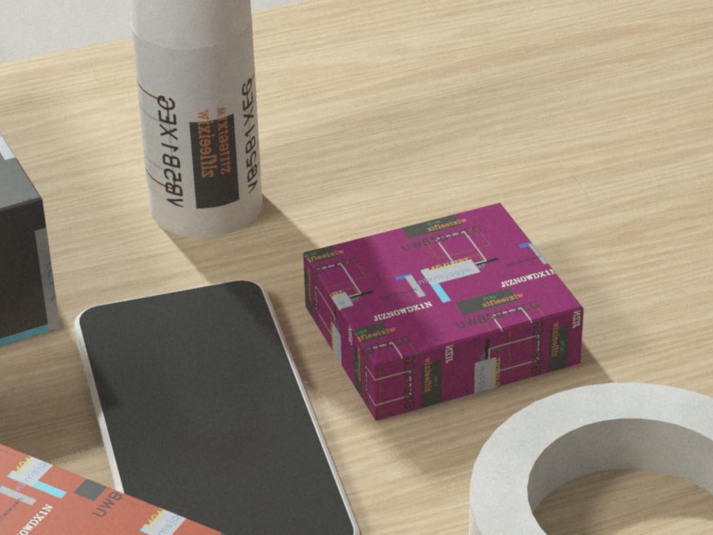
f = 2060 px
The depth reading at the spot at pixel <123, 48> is 97.1 cm.
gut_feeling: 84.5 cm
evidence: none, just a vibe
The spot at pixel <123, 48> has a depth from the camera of 97.1 cm.
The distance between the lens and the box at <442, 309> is 76.4 cm.
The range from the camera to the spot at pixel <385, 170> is 88.6 cm.
